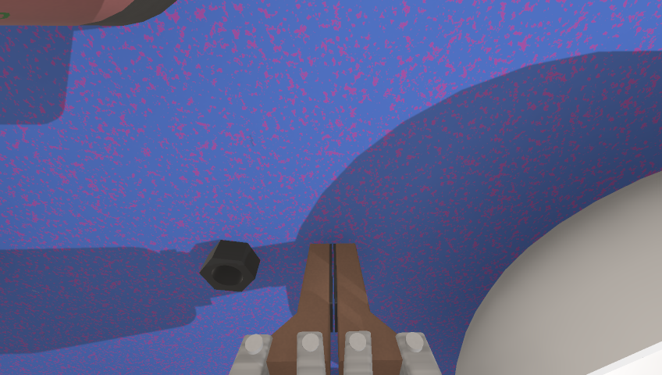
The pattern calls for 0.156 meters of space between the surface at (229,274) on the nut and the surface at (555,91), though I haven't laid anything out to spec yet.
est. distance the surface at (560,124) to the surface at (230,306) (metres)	0.158
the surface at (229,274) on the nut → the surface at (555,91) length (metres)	0.136
